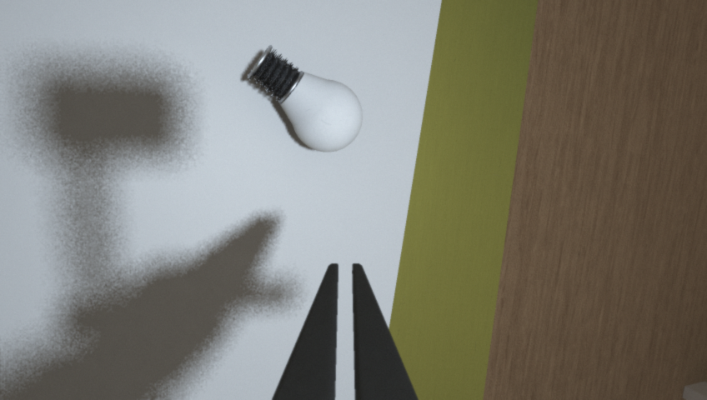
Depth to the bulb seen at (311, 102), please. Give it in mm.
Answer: 245 millimeters.
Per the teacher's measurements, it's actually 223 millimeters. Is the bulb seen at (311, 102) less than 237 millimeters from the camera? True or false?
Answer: True.
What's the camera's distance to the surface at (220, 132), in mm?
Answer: 242 millimeters.
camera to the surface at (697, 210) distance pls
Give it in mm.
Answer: 1822 millimeters.
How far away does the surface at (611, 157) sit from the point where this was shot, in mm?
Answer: 1550 millimeters.
